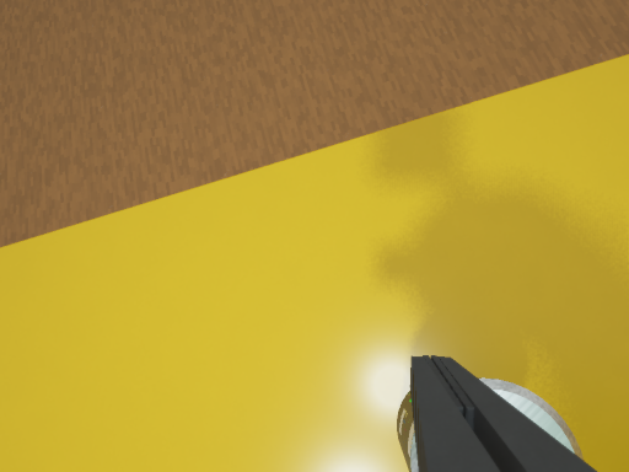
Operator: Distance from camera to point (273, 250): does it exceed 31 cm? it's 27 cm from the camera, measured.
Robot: No
